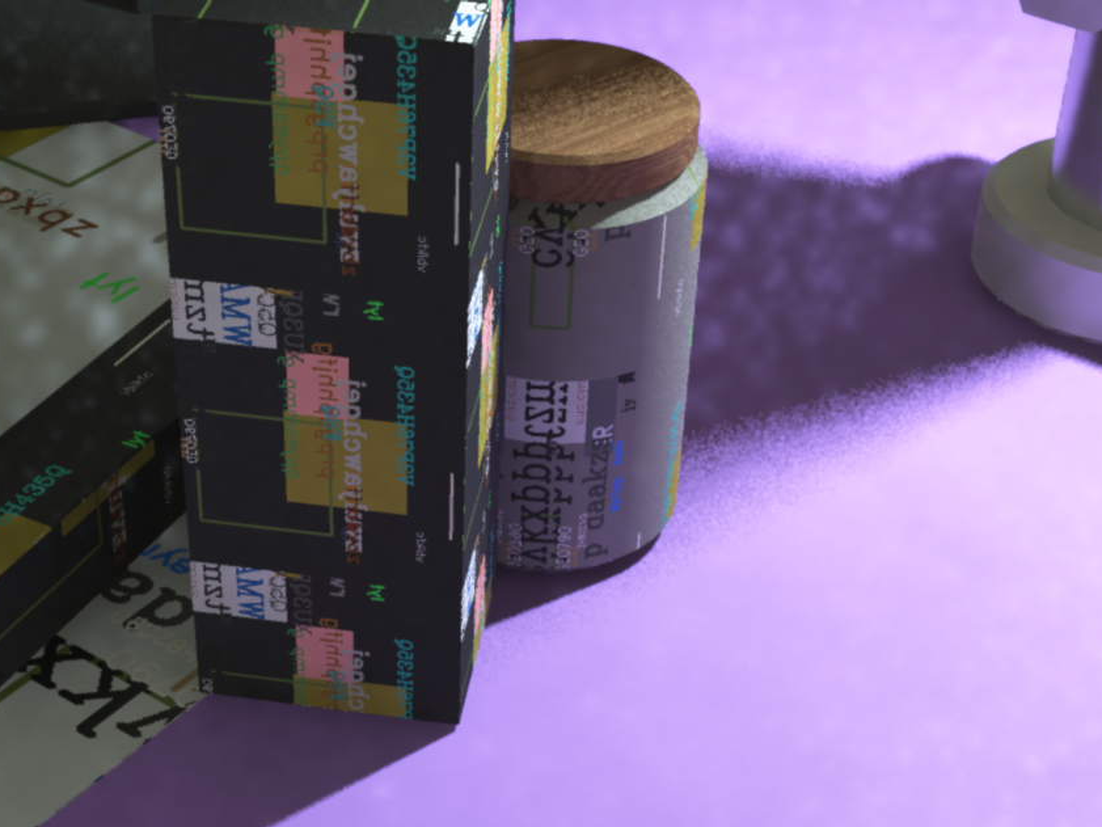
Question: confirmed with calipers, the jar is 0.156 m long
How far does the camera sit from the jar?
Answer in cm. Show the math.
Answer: Physical size ≈ 15.6 cm (as stated)
Edges: (595, 565), (612, 45)
Apparent size = √((612 − 595)² + (565 − 45)²) = 520 px
Focal length ≈ 2200 px
Depth = focal length × physical size ÷ apparent size = 2200 × 15.6 ÷ 520 = 66.0 cm
